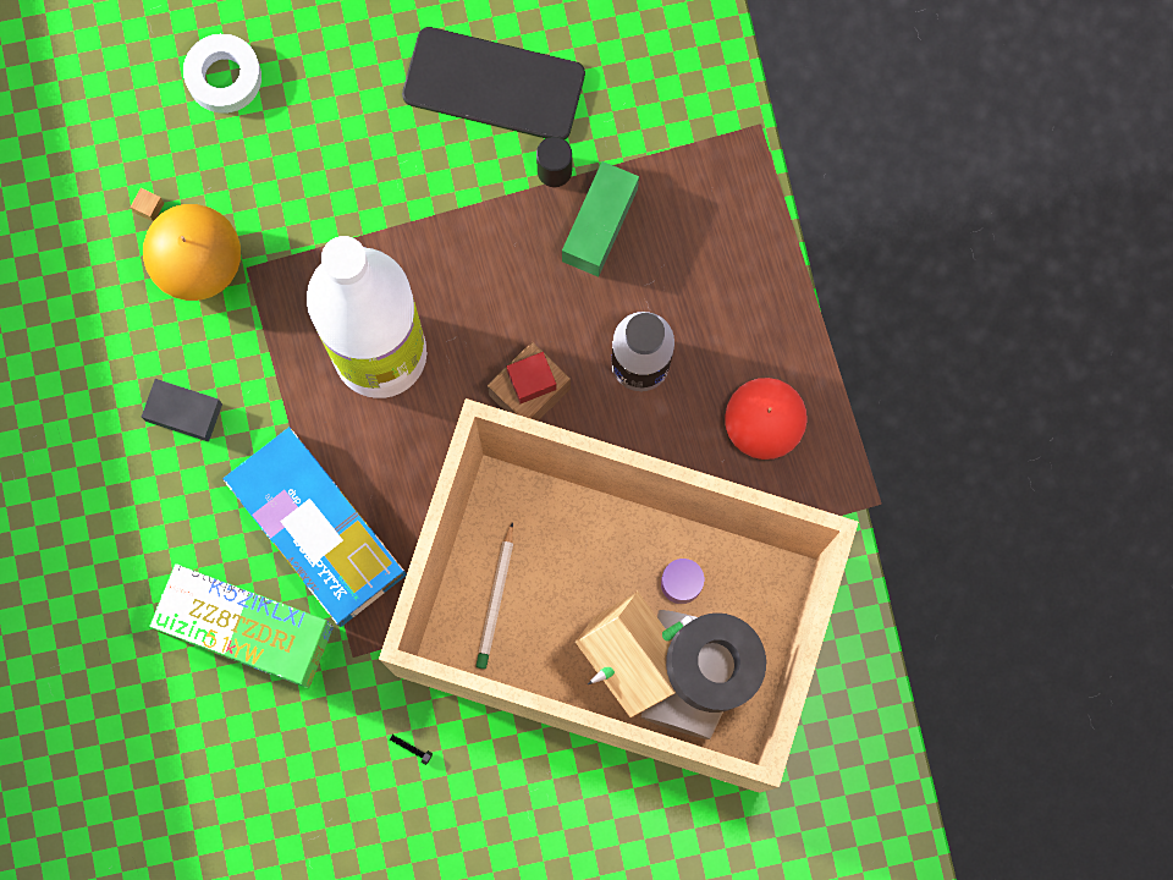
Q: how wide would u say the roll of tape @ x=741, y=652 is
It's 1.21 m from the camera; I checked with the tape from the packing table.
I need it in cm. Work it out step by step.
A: Depth = 121.0 cm (from the question)
Edges: (673, 684), (760, 640)
Size in pixels = sqrt((760 - 673)**2 + (684 - 640)**2) = 97 px
Focal length ~ 2260 px
True size = depth * size in pixels / focal length = 121.0 * 97 / 2260 = 5.2 cm
